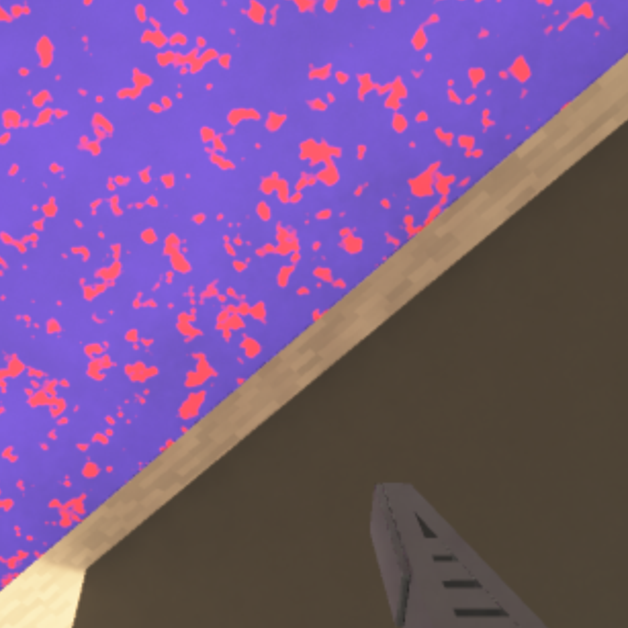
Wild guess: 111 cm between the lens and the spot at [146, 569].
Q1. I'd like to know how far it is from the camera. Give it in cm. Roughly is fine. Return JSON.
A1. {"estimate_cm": 104}

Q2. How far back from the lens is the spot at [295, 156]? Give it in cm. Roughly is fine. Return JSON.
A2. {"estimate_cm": 34}

